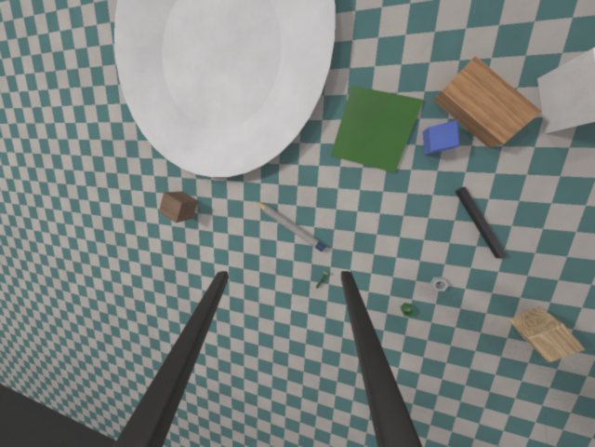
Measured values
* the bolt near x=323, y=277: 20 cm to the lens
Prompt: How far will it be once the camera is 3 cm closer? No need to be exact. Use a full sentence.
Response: That comes to 17 cm.

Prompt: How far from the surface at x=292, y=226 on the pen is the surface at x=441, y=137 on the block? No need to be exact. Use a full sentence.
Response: Measured in 3D, the distance from the surface at x=441, y=137 on the block to the surface at x=292, y=226 on the pen is 13 cm.

